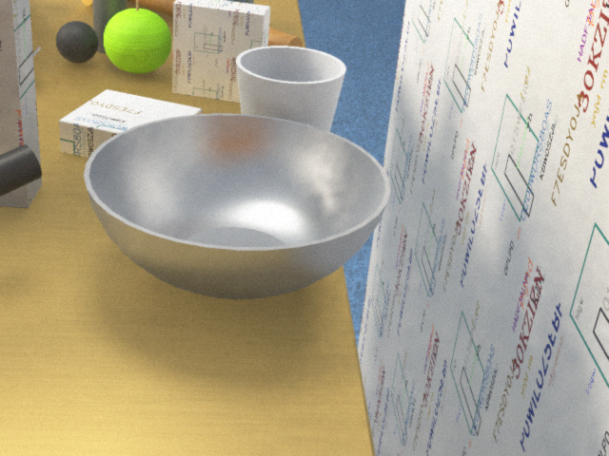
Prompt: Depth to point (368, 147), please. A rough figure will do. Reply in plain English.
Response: Somewhere near 102 inches.

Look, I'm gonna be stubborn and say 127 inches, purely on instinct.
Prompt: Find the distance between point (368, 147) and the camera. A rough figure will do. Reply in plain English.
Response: 102 inches or so.

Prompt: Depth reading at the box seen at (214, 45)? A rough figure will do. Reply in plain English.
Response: Roughly 31 inches.

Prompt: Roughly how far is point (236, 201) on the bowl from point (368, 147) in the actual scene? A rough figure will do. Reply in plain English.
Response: Looks like 78 inches.

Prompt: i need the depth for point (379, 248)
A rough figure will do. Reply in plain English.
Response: Depth: 50 inches.

